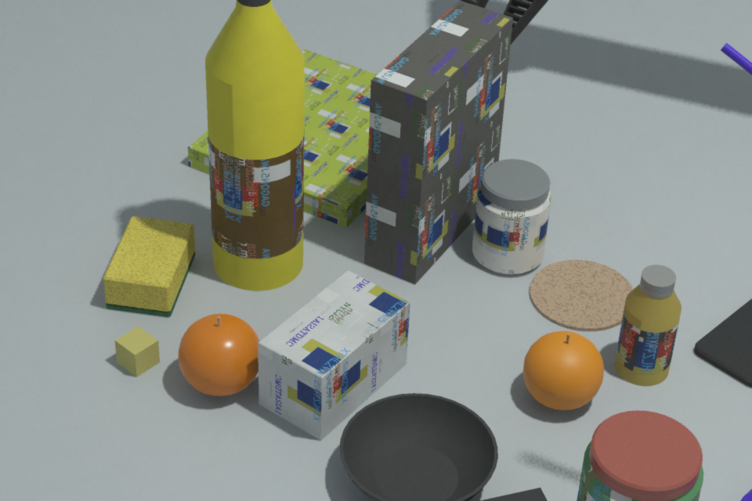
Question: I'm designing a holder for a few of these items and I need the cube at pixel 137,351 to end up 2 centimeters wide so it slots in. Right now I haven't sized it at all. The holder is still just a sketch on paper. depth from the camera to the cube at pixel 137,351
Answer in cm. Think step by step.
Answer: Actual span ≈ 4.2 cm
Opposite edges: (118, 363), (156, 339)
Apparent span = √((156 − 118)² + (363 − 339)²) = 45 px
Focal length ≈ 1610 px
Depth = focal length × actual span / apparent span = 1610 × 4.2 / 45 = 150.3 cm
